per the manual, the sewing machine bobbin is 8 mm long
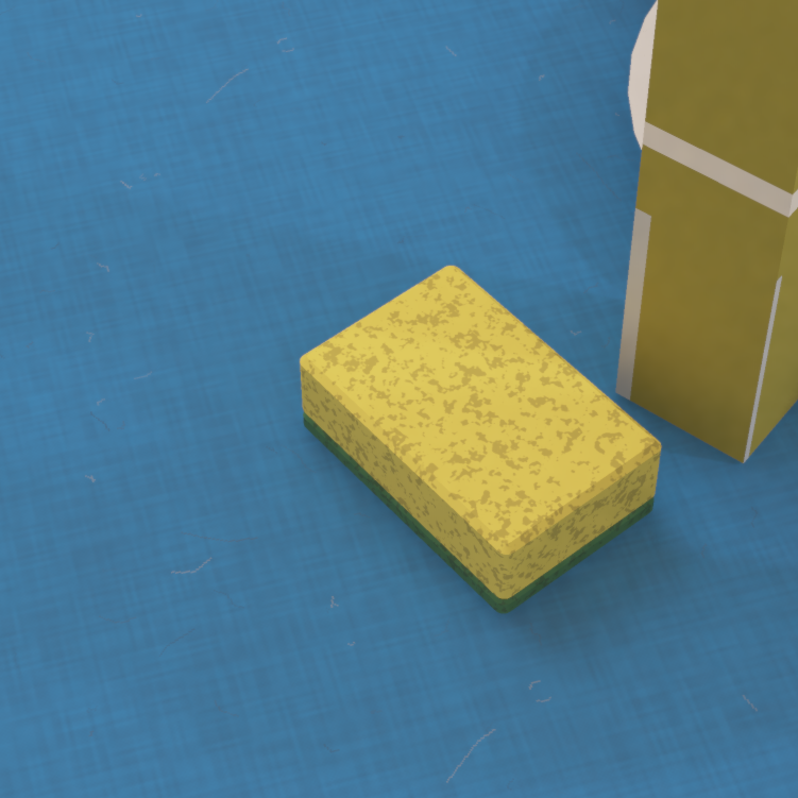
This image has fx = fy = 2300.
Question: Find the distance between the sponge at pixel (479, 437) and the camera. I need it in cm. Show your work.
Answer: Real size ≈ 9.2 cm
Edges: (362, 318), (599, 547)
Apparent size = √((599 - 362)² + (547 - 318)²) = 330 px
Depth = focal length × real size / apparent size = 2300 × 9.2 / 330 = 64.1 cm
